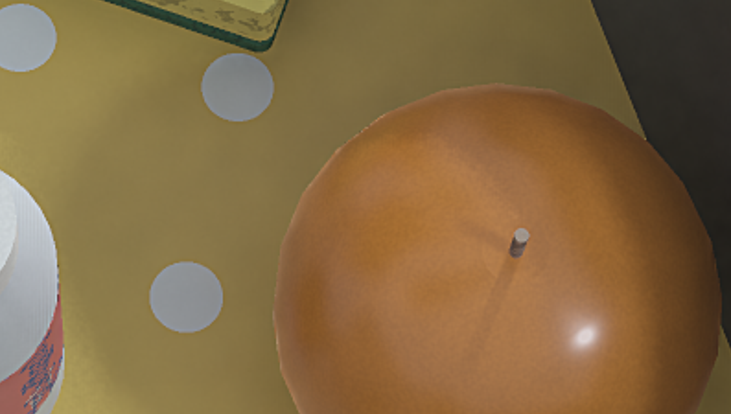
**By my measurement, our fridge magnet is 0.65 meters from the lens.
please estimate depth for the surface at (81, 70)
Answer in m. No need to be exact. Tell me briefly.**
The camera is separated from the surface at (81, 70) by 0.73 meters.

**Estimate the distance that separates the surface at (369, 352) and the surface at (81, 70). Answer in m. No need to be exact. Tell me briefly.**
From the surface at (369, 352) to the surface at (81, 70) it is 0.11 meters.

